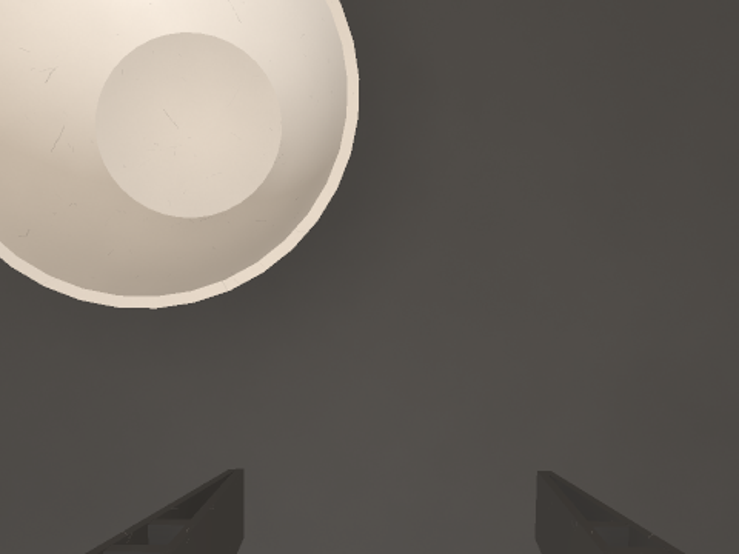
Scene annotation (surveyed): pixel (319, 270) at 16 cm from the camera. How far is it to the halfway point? 8 cm
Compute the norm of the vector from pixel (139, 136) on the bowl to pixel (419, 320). 11 cm
